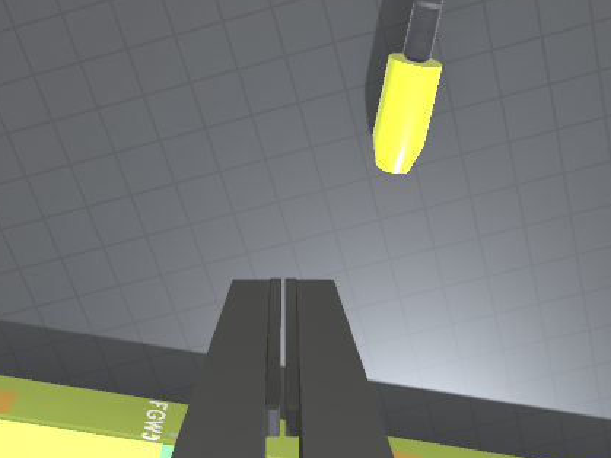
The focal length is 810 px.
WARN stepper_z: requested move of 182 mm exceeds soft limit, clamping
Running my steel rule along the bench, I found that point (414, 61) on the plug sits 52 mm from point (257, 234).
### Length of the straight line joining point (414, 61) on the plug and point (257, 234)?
52 mm.

